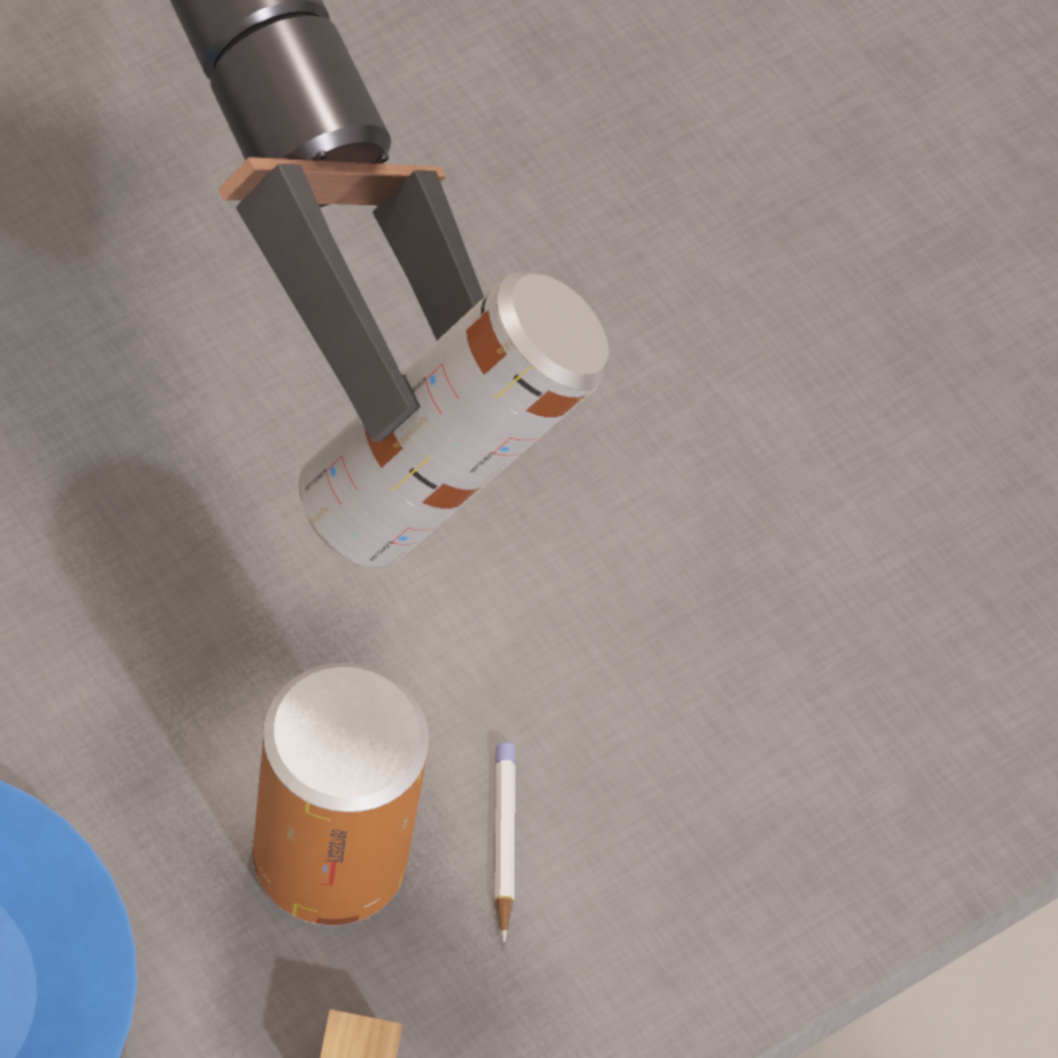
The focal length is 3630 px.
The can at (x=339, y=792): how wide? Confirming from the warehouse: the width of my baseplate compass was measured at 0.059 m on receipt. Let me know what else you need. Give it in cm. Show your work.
Distance from the camera ≈ 145.5 cm
Edge pixels: (259, 786), (418, 802)
Span in the image = √((418 − 259)² + (802 − 786)²) = 160 px
True span = distance from the camera × span in the image ÷ focal length = 145.5 × 160 ÷ 3630 = 6.4 cm
